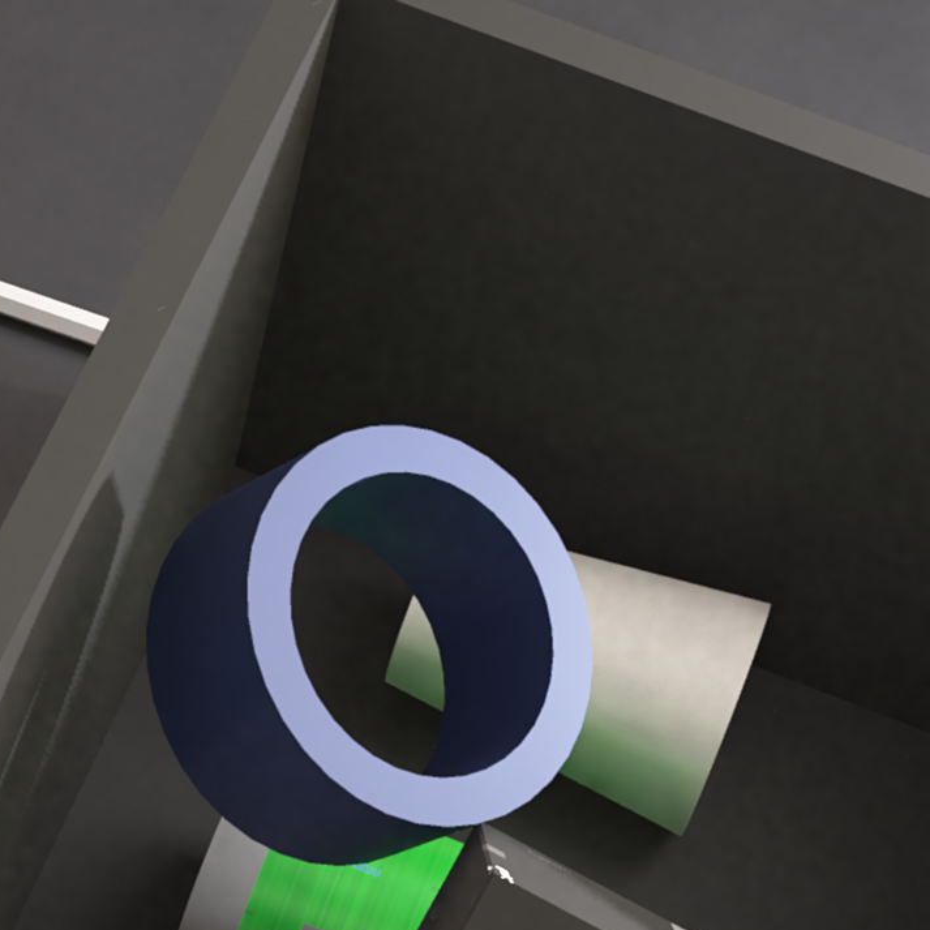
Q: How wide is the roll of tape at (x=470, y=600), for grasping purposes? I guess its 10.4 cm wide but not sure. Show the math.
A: Distance ~ 97.2 cm
Opposite edges: (172, 750), (566, 552)
Apparent size = sqrt((566 - 172)**2 + (750 - 552)**2) = 441 px
Focal length ~ 3970 px
Real size = distance * apparent size / focal length = 97.2 * 441 / 3970 = 10.8 cm
